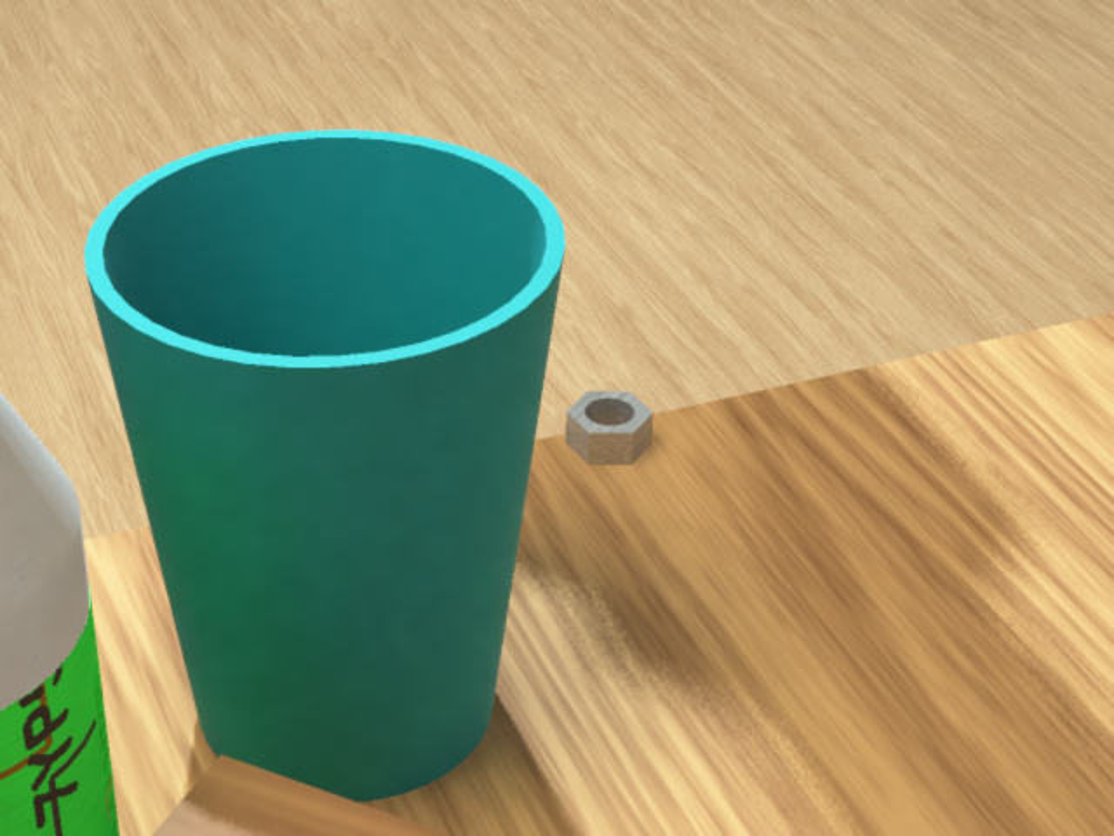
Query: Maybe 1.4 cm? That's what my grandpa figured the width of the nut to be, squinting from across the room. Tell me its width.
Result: 1.8 cm
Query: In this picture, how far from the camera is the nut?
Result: 49.4 cm
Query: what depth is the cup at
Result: 36.1 cm
